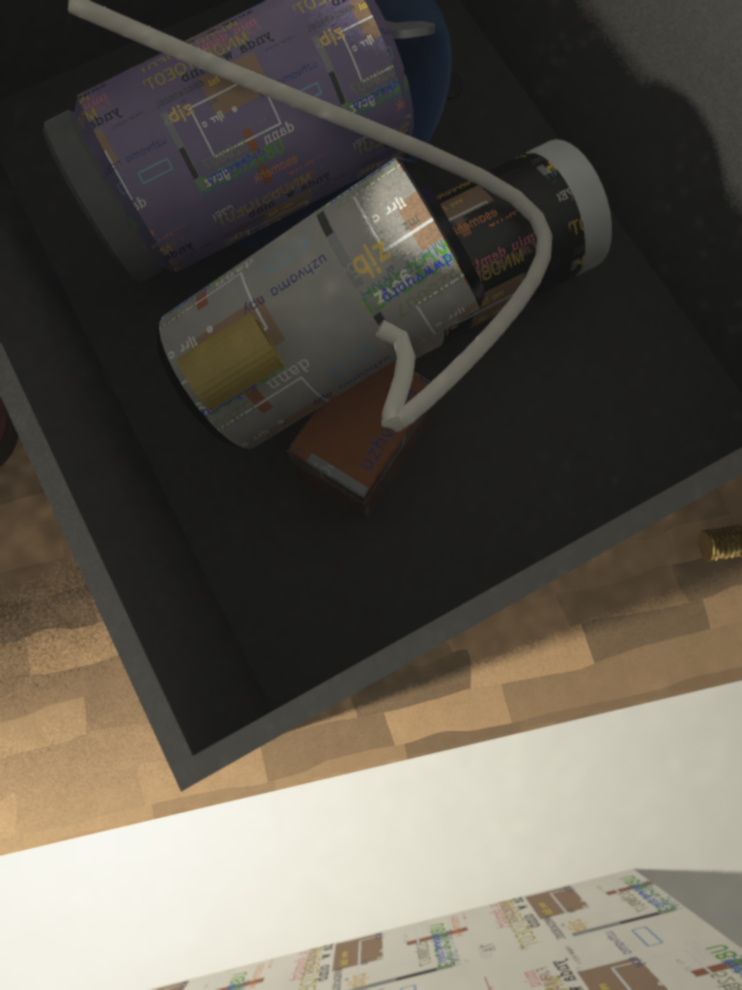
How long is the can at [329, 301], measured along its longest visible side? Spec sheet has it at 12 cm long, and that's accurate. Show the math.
Actual size = 12.0 cm (as stated)
No estimate is needed, so the answer is 12.0 cm.
